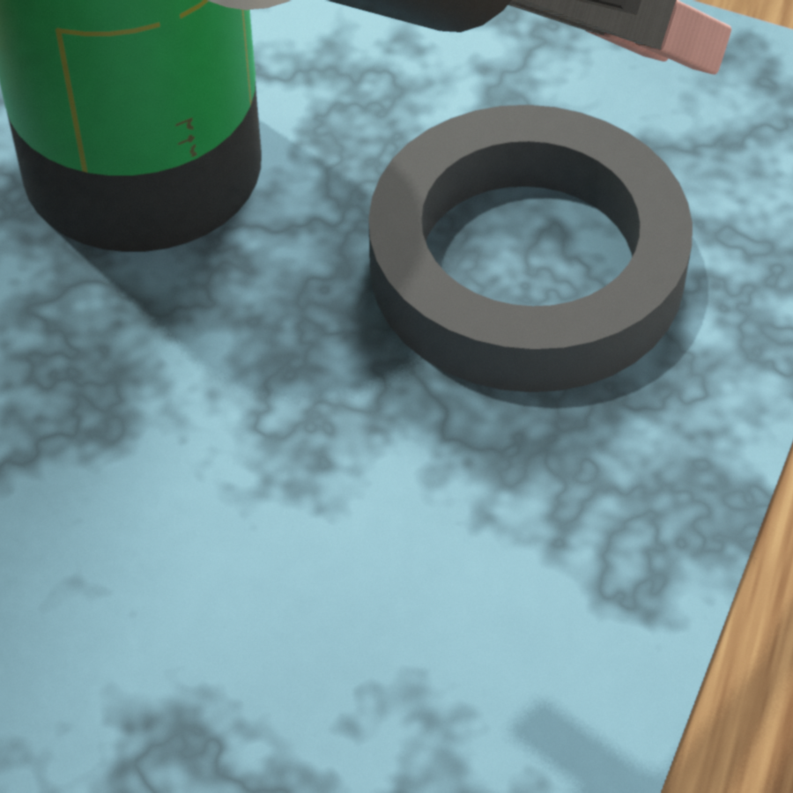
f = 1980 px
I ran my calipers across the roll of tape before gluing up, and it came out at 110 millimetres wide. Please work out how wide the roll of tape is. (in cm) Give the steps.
Physical size = 11.0 cm (your figure)
There's nothing to calculate: the width is 11.0 cm.
